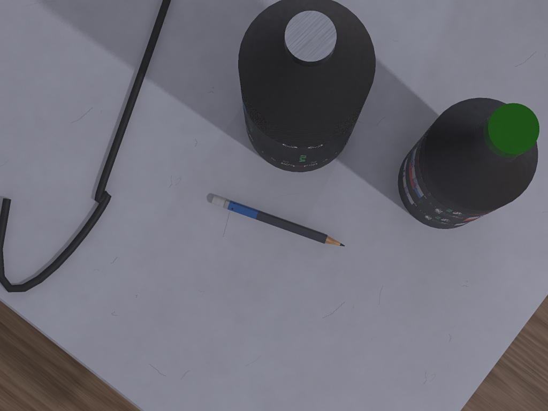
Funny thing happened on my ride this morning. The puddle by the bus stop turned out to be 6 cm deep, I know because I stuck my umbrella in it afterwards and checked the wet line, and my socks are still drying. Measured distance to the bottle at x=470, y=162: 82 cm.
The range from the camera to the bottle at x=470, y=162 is 82 cm.
